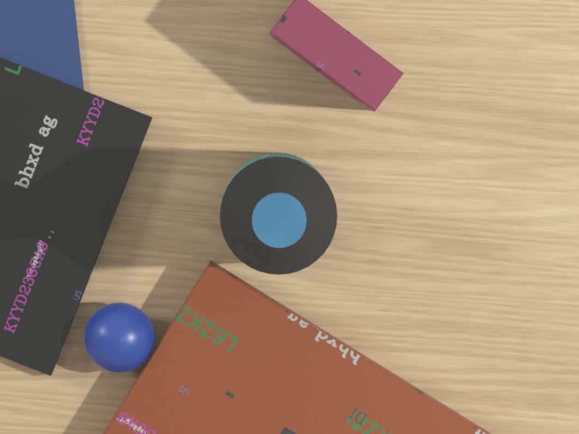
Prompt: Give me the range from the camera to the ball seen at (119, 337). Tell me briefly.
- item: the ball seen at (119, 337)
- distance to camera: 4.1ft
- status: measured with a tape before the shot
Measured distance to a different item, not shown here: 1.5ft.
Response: The ball seen at (119, 337) has a depth from the camera of 4.1ft.

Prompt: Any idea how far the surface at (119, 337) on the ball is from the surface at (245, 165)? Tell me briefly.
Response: Going straight from the surface at (119, 337) on the ball to the surface at (245, 165) covers 0.3ft.

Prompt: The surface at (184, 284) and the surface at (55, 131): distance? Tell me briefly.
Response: Measured in 3D, the distance from the surface at (184, 284) to the surface at (55, 131) is 0.3ft.

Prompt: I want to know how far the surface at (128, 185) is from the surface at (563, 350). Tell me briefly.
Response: The 3D distance between the surface at (128, 185) and the surface at (563, 350) comes to 0.7ft.

